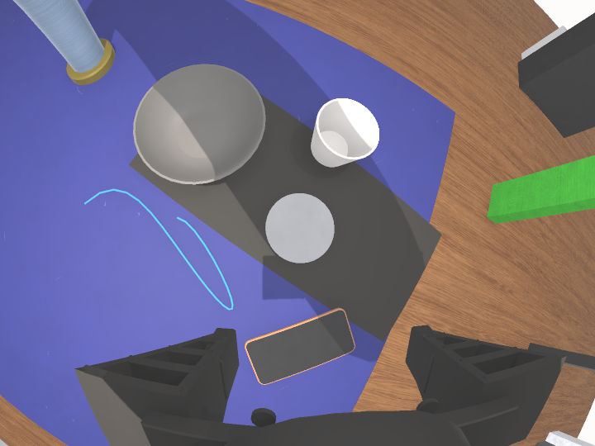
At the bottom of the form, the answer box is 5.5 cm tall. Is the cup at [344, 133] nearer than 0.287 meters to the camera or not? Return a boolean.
false
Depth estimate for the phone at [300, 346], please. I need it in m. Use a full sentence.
The z-distance from the camera to the phone at [300, 346] is 0.374 meters.
